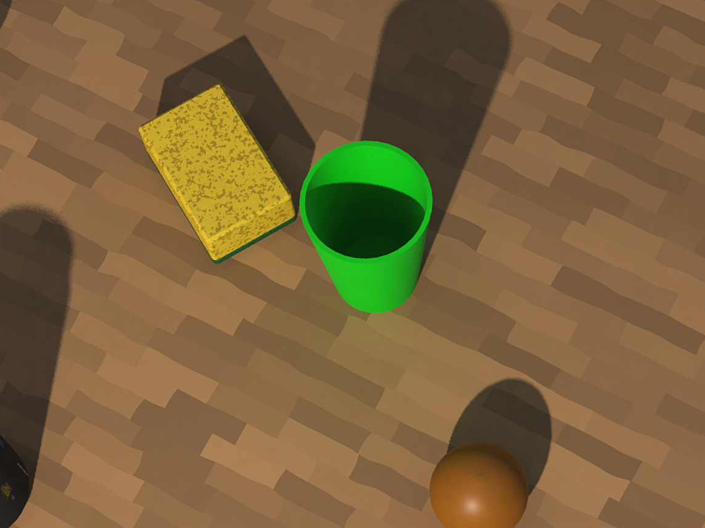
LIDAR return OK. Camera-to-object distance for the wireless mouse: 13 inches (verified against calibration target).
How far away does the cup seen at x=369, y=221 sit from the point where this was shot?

46.1 inches

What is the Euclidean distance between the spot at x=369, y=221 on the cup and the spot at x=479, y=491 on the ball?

7.5 inches

